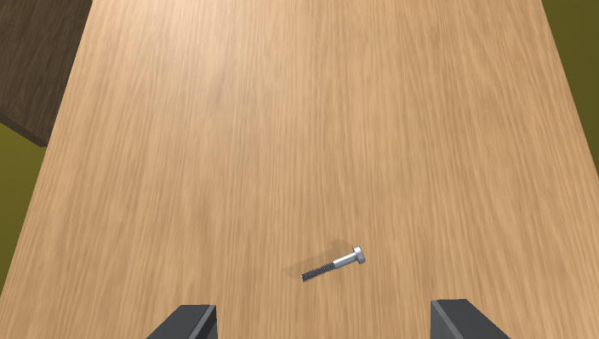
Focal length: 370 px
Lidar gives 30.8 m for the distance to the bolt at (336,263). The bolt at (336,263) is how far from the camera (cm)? Roughly 30.8 cm. The 30.8 m figure must have the wrong number or unit.
